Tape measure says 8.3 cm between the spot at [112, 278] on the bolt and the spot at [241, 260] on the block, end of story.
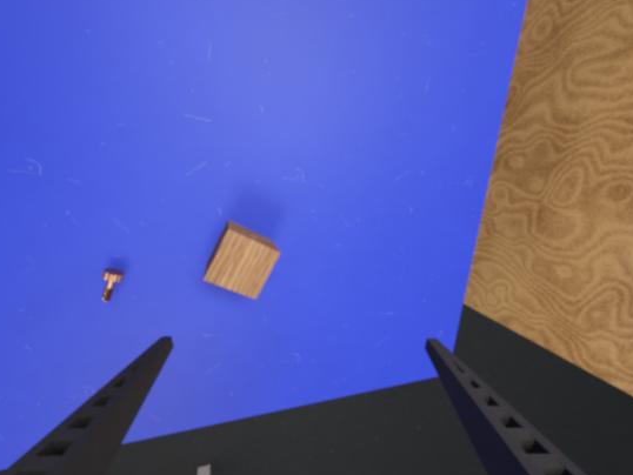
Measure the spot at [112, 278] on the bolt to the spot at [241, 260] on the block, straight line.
8.3 cm.
